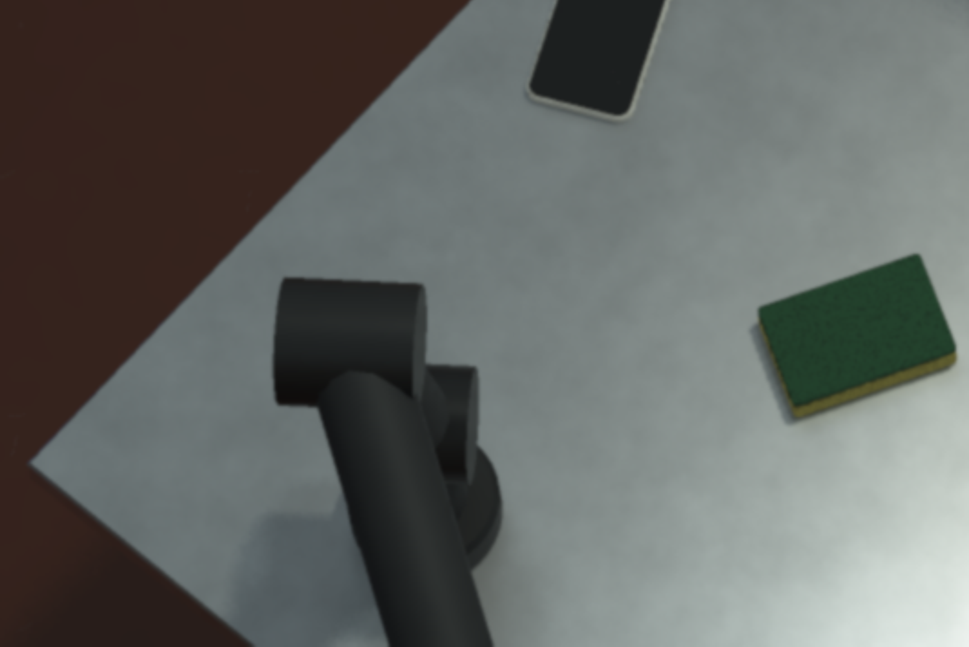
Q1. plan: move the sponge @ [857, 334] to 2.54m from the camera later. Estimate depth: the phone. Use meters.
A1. 5.47m

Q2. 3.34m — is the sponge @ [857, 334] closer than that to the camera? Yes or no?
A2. No

